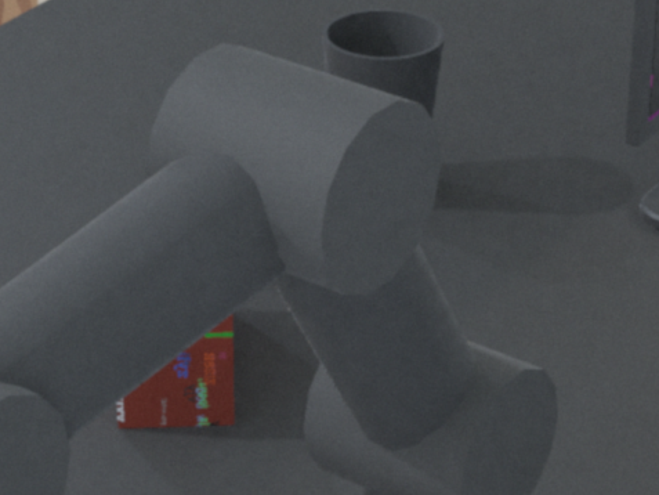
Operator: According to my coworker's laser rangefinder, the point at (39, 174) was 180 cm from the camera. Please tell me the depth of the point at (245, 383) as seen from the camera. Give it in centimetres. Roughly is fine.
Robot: 156 cm from the camera.
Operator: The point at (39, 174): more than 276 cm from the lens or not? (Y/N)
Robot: N
